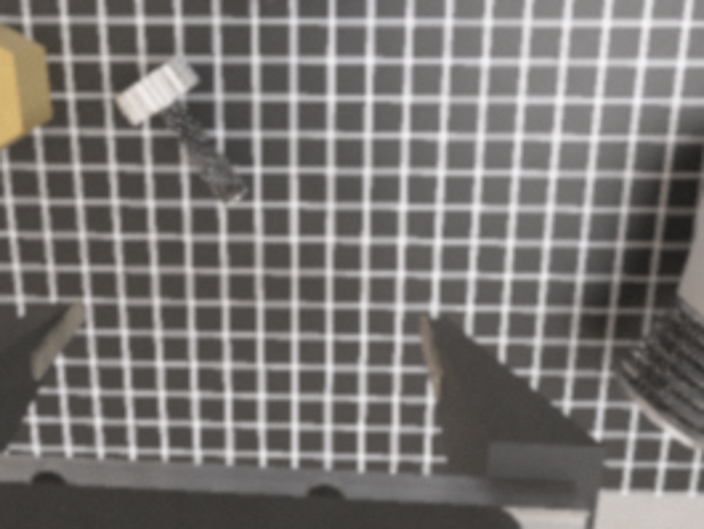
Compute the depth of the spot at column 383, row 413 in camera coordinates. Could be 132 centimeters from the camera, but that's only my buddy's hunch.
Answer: 20 centimeters.
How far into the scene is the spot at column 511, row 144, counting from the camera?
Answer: 17 centimeters.
